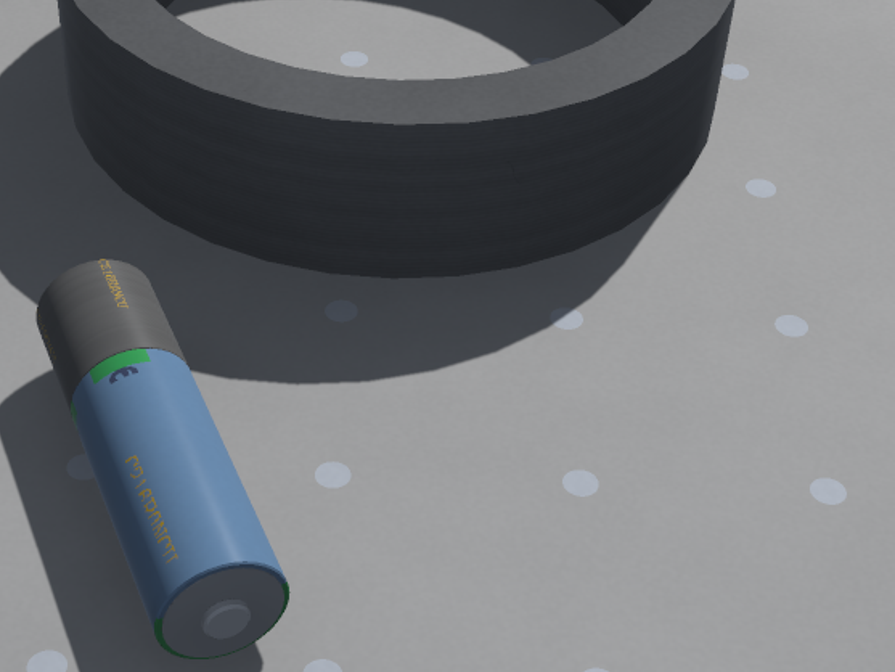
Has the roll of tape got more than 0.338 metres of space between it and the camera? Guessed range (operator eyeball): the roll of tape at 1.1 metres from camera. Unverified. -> No.
